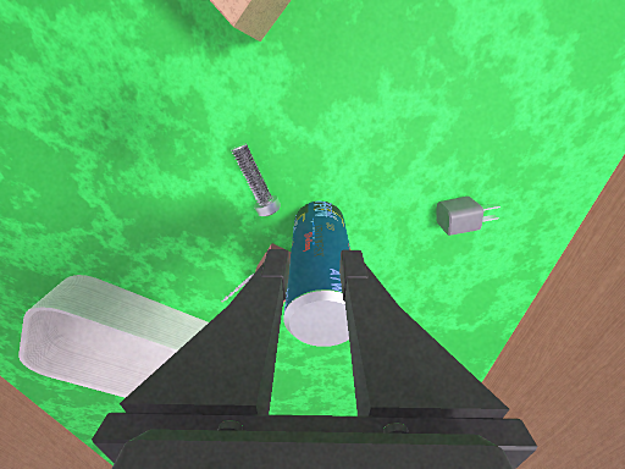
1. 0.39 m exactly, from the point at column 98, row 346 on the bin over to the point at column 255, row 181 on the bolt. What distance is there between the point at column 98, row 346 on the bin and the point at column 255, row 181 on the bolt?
0.39 m.
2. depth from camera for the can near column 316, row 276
About 0.167 m.
